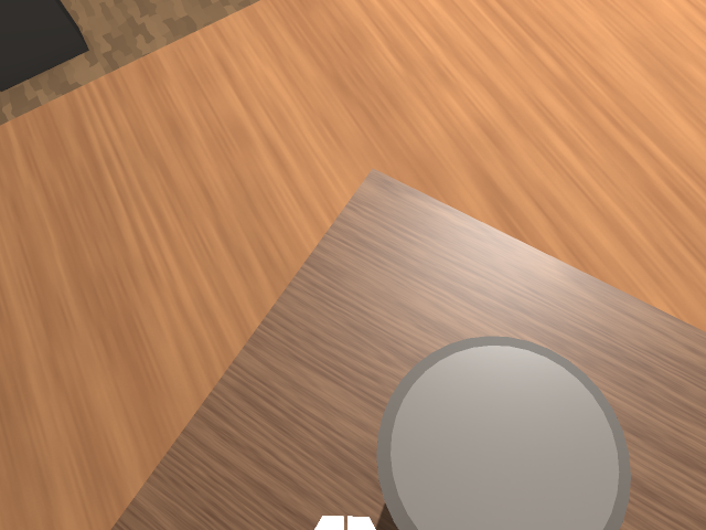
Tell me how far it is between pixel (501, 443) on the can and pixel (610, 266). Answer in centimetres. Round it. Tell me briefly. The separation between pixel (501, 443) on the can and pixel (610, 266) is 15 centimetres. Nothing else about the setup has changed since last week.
From what you told me, 15 centimetres.
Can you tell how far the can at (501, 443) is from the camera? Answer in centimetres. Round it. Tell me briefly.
Depth: 13 centimetres.
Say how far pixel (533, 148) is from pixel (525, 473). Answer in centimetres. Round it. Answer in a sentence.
It comes to 19 centimetres.
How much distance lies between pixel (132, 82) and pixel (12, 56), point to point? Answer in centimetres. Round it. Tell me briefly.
114 centimetres
